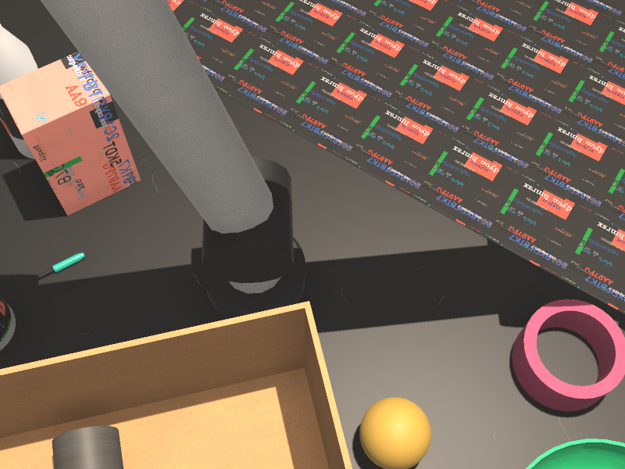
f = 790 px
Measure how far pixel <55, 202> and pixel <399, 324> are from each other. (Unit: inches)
15.9 inches.
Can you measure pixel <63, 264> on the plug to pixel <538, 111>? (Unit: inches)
52.4 inches.
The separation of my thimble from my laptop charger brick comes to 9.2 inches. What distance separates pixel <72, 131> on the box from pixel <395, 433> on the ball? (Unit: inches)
16.4 inches.
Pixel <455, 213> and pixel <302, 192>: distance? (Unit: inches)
35.6 inches.
